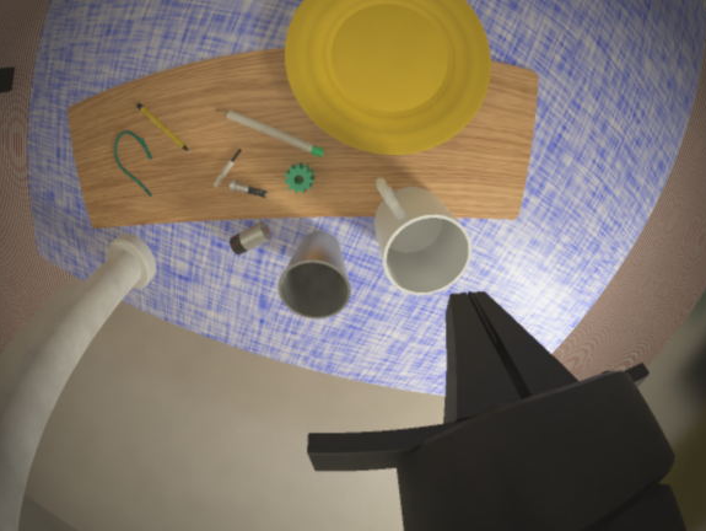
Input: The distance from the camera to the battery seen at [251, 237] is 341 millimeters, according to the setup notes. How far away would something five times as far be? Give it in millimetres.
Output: 1705 millimeters
